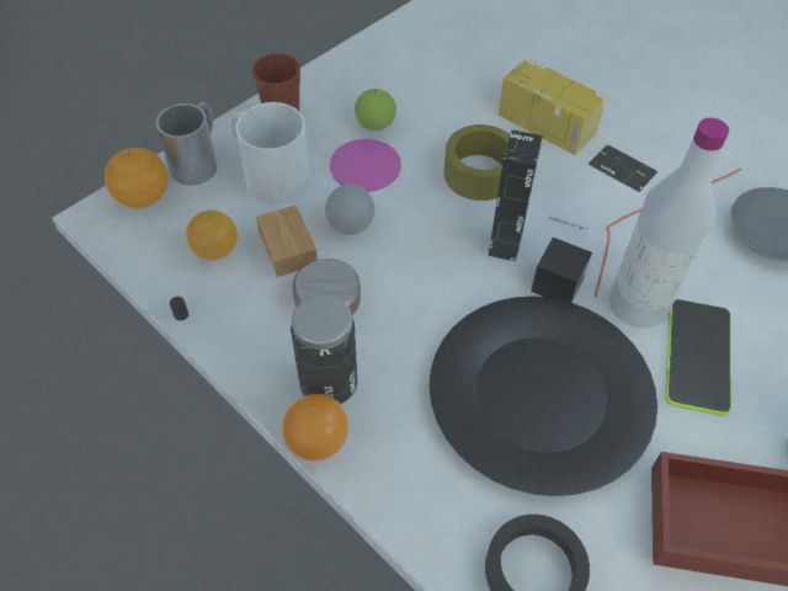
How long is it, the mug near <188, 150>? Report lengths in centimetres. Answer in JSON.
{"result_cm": 11.1}

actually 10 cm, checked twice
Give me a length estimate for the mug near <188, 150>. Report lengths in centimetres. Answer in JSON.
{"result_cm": 10}

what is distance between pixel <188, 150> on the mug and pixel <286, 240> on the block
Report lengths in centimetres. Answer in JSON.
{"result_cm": 17.3}

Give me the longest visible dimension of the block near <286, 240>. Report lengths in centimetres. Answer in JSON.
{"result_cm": 7.8}

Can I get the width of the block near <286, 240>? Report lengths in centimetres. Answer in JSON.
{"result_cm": 5.3}

